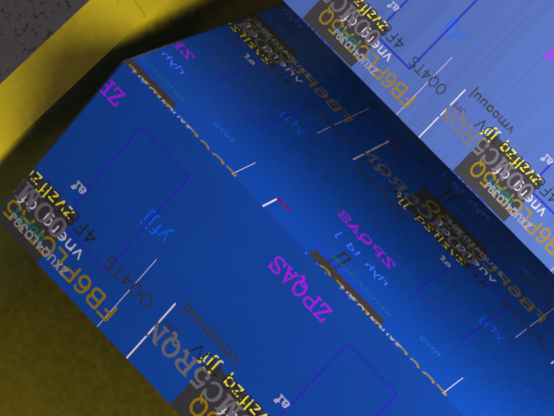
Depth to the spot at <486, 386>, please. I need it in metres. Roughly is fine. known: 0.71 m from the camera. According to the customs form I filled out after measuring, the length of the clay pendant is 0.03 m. 0.71 m
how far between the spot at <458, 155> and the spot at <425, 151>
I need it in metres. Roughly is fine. 0.1 m
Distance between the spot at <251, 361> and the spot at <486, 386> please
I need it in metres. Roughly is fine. 0.06 m
